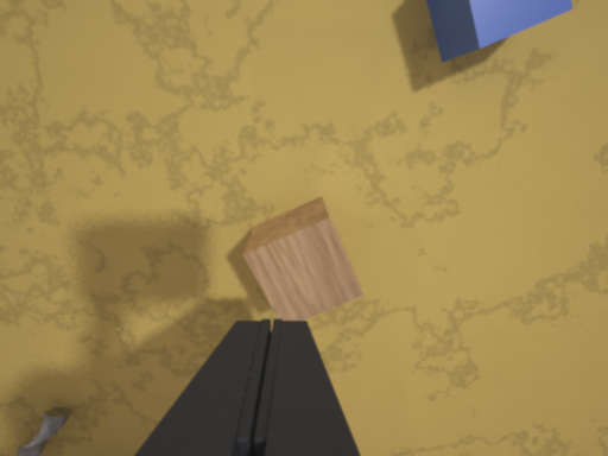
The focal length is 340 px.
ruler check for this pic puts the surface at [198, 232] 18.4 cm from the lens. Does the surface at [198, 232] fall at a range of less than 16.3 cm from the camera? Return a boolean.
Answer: False
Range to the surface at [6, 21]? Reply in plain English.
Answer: The surface at [6, 21] is at a depth of 15.1 cm.
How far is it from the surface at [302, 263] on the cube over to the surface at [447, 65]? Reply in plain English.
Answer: Going straight from the surface at [302, 263] on the cube to the surface at [447, 65] covers 11.6 cm.
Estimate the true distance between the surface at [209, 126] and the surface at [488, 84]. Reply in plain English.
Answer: Taking depth into account, the surface at [209, 126] and the surface at [488, 84] are 13.7 cm apart.
